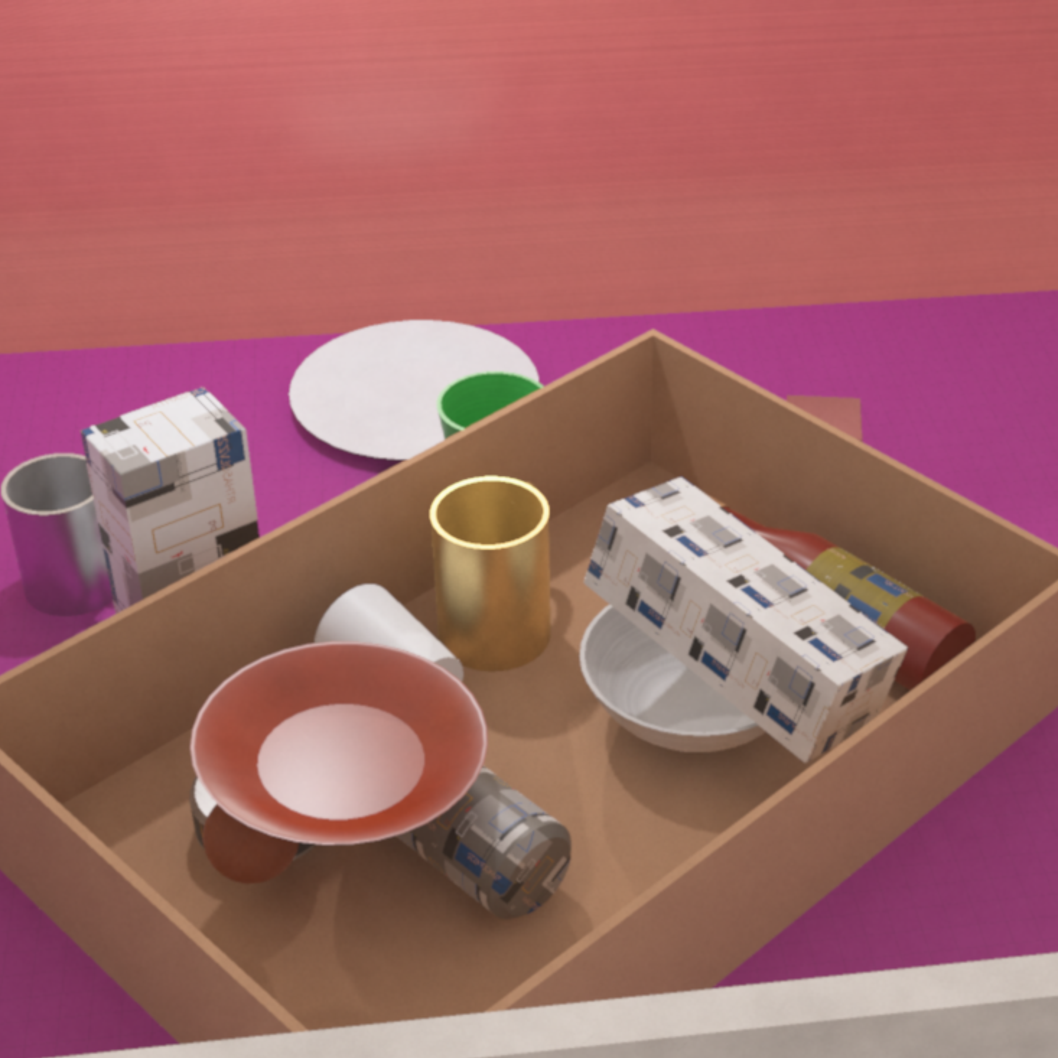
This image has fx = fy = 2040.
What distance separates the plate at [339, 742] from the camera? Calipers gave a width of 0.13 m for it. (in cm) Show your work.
Physical size ≈ 13.0 cm (as stated)
Edges: (191, 743), (487, 743)
Apparent size = 487 - 191 = 296 px
Depth = focal length × physical size / apparent size = 2040 × 13.0 / 296 = 89.6 cm
